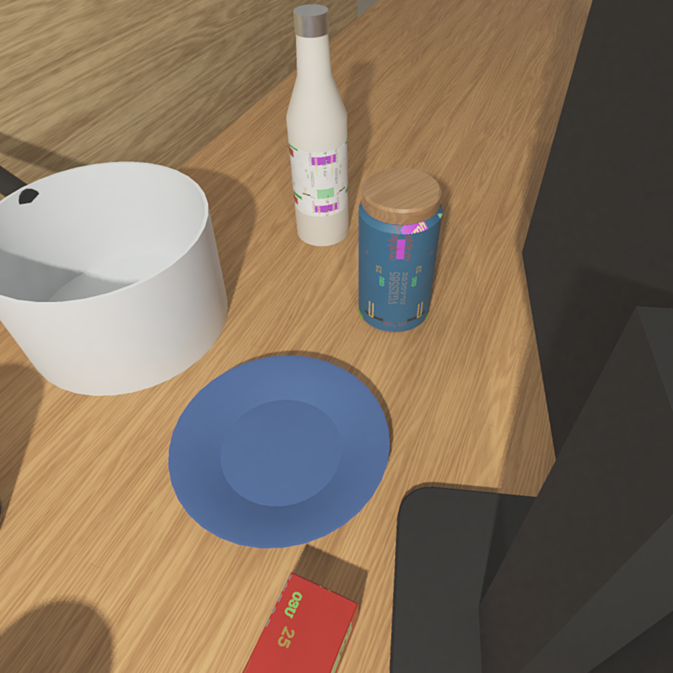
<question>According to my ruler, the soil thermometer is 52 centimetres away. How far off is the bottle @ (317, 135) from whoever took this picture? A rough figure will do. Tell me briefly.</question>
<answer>Measured from the camera, the bottle @ (317, 135) is 53 centimetres away.</answer>
